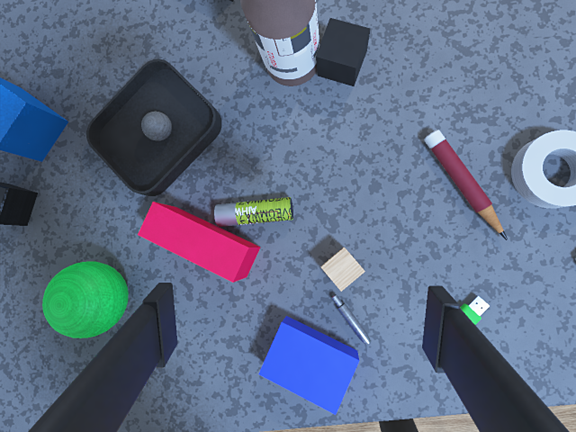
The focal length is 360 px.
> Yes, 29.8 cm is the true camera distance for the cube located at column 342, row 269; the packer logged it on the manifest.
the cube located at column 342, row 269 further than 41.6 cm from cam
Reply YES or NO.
NO.
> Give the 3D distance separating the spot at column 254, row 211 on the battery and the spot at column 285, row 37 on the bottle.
The distance from the spot at column 254, row 211 on the battery to the spot at column 285, row 37 on the bottle is 14.2 cm.
